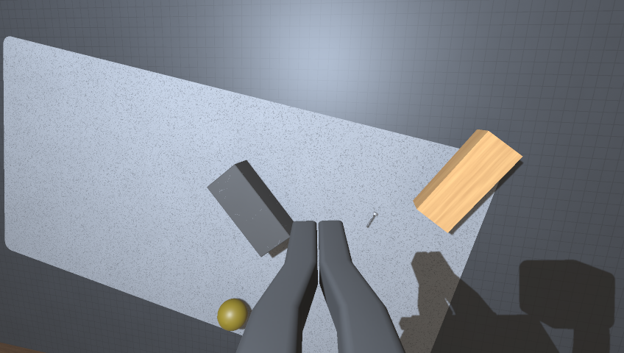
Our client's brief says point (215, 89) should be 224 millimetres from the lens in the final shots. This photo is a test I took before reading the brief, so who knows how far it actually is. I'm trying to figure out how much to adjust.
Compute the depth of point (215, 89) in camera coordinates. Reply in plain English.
The distance from the camera to point (215, 89) is 394 millimetres.
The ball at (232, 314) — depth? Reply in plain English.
Along the camera's viewing axis, the ball at (232, 314) is 413 millimetres out.
